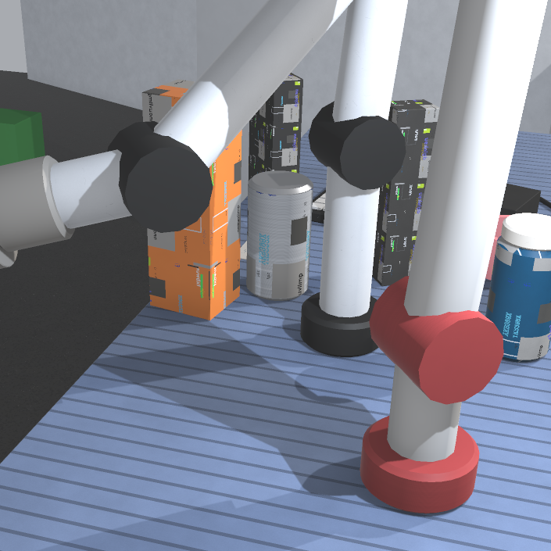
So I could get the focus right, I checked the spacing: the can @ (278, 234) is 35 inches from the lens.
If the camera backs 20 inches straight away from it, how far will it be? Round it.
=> 55 inches
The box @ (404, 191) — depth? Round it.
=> 36 inches
